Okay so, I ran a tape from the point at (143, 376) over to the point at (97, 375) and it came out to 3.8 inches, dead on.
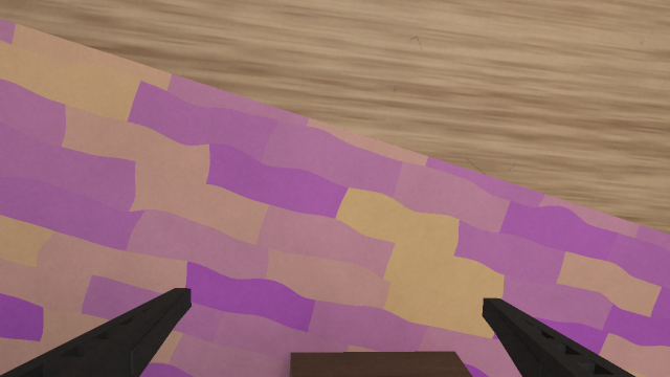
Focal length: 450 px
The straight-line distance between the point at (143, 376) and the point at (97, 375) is 3.8 inches.
